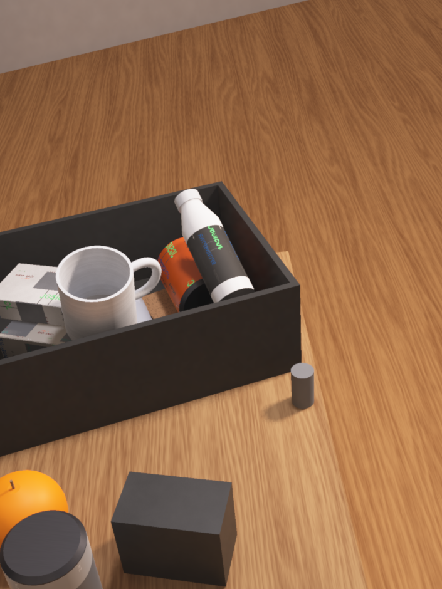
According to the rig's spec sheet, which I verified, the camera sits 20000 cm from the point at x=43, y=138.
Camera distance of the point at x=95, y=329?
79.1 cm

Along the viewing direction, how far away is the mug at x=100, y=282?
84.9 cm

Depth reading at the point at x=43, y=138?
20000 cm can't be right. It looks like about 297 cm.

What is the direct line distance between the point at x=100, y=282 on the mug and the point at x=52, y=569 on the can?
36.2 cm

